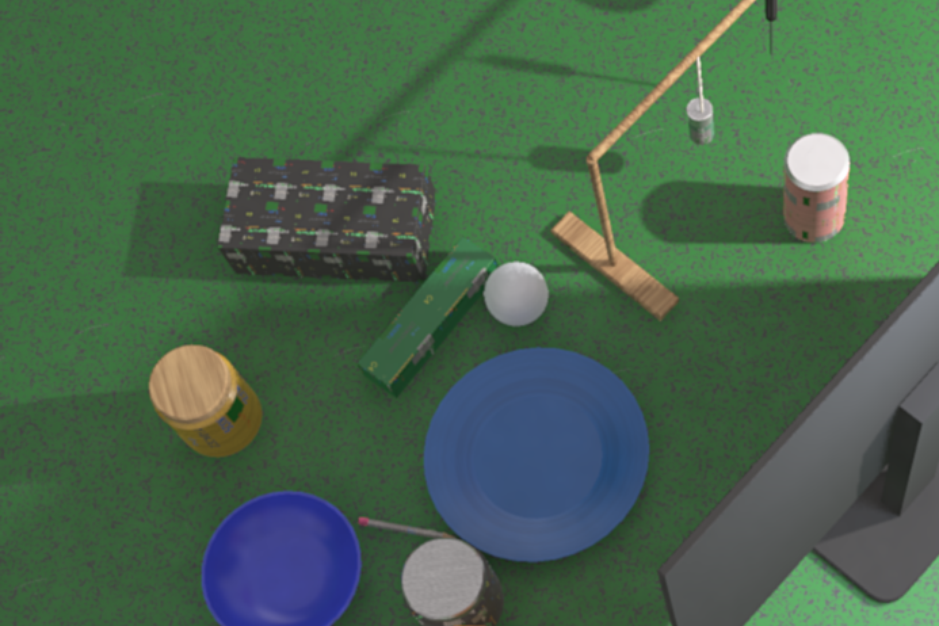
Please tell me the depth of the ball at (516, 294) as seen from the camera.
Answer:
1.68 metres
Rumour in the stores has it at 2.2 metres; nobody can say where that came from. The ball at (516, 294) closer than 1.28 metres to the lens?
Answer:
no
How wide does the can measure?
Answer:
0.06 metres
